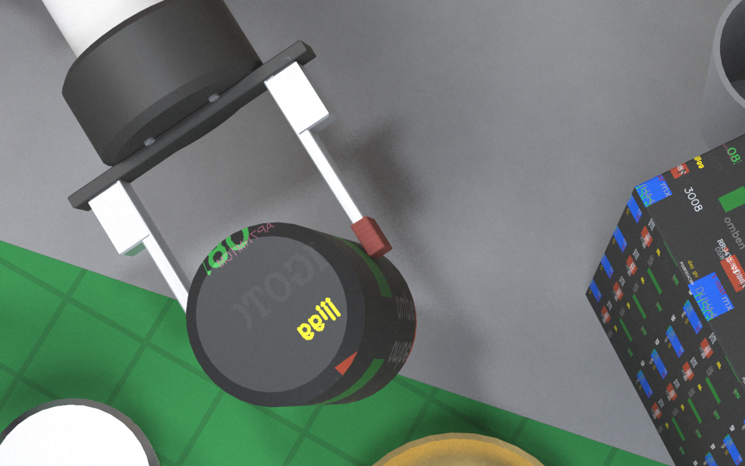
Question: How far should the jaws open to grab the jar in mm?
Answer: 72

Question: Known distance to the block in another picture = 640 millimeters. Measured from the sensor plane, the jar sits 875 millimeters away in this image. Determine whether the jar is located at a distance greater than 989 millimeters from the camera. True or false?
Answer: False

